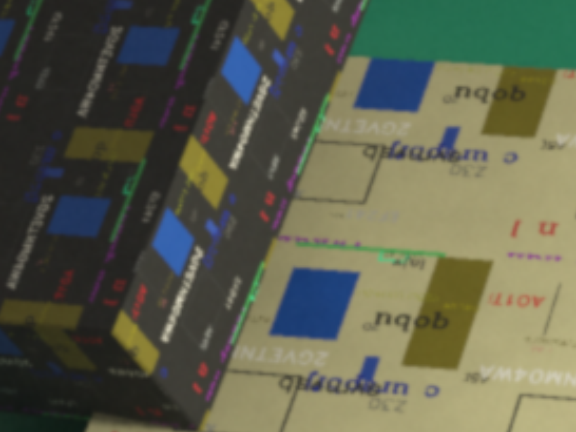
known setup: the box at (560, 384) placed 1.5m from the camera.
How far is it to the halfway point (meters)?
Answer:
0.75
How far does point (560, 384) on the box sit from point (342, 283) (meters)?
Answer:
0.09
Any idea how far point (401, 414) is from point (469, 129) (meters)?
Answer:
0.13
